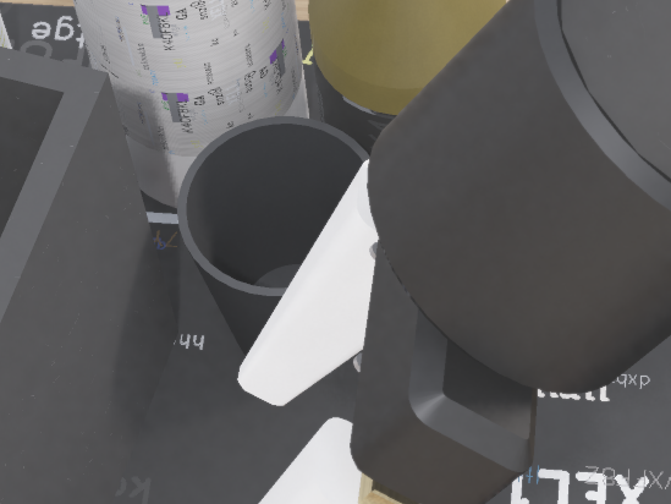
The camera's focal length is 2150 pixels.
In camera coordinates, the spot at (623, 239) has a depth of 40 centimeters.
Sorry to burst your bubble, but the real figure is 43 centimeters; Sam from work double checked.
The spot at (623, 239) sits 43 centimeters from the camera.
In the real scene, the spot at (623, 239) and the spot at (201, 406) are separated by 43 centimeters, point to point.
